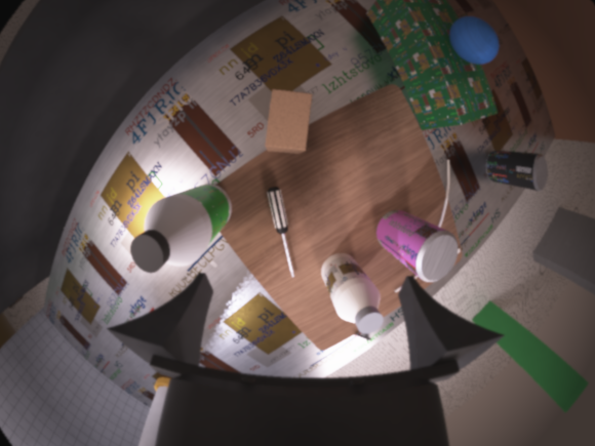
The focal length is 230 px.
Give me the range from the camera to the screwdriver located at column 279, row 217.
The screwdriver located at column 279, row 217 sits about 30.3 centimetres away.
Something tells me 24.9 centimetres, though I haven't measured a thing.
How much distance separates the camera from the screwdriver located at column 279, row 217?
It's about 30.3 centimetres away.
